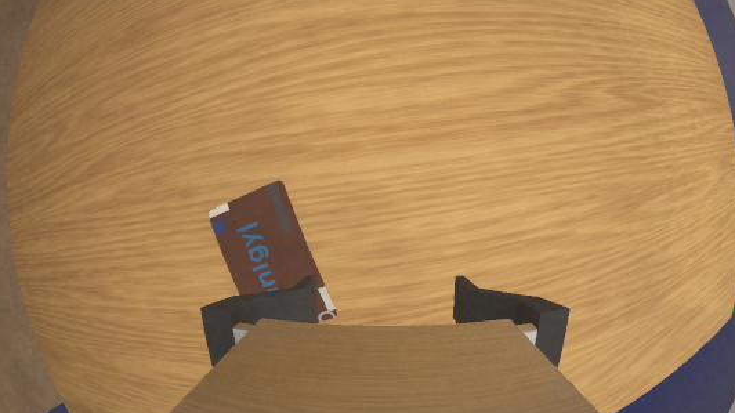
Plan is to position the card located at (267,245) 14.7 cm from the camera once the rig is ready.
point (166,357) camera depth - 17.4 cm
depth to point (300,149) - 16.6 cm
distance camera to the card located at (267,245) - 16.7 cm
